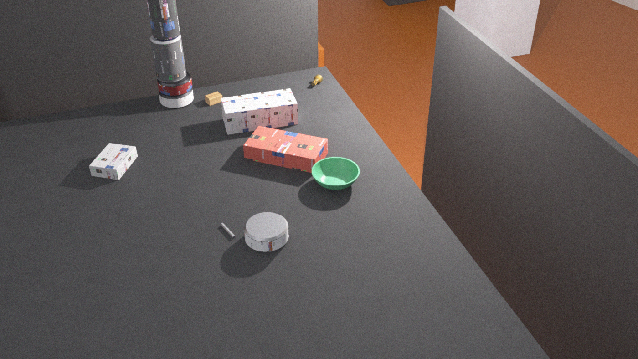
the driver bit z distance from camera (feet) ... 4.4
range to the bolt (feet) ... 5.9
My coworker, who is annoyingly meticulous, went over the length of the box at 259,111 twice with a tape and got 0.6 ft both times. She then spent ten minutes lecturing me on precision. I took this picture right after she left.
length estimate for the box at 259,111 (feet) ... 0.6
